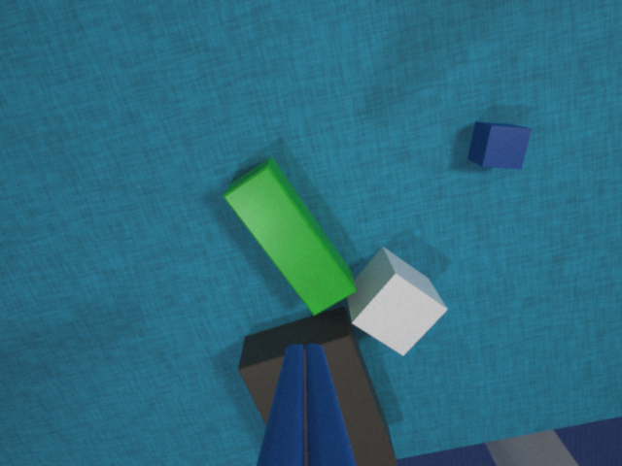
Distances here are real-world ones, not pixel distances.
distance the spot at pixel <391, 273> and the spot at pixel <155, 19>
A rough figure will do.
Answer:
~19 cm
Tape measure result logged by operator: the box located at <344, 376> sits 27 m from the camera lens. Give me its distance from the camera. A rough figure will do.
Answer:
I think there's been a mix-up: it looks like 27 cm, not 27 m.
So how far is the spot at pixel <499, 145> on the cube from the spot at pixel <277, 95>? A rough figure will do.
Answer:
~13 cm
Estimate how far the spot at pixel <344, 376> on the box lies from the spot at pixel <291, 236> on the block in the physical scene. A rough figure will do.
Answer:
~10 cm
